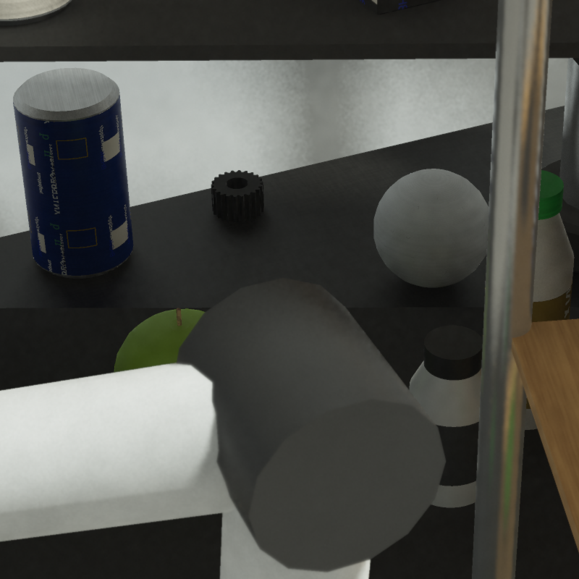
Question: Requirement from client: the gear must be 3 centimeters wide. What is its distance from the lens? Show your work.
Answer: Actual size ~ 3.4 cm
Opposite edges: (212, 197), (263, 195)
Size in the image = sqrt((263 - 212)**2 + (197 - 195)**2) = 51 px
Focal length ~ 1740 px
Distance from the camera = focal length * actual size / size in the image = 1740 * 3.4 / 51 = 116.0 cm
